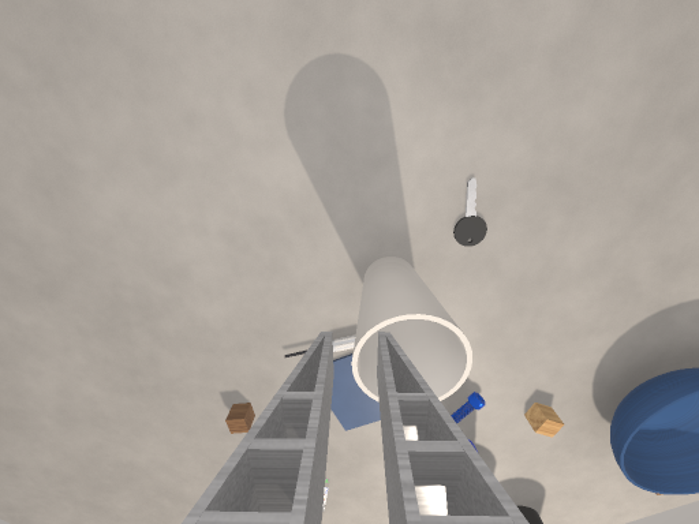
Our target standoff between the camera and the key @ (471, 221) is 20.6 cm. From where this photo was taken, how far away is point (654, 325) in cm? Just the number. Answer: 26.5
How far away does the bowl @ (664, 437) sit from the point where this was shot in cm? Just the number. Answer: 31.1
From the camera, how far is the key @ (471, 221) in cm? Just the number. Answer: 22.7
